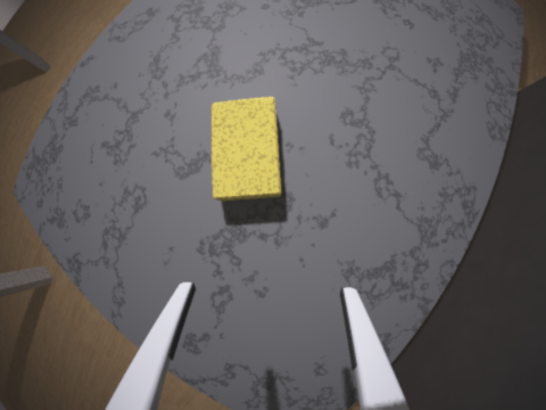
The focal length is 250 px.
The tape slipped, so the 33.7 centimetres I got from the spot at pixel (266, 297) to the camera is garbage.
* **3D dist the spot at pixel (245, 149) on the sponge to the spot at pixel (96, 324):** 143.1 centimetres
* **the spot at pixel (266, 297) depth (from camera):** 25.9 centimetres
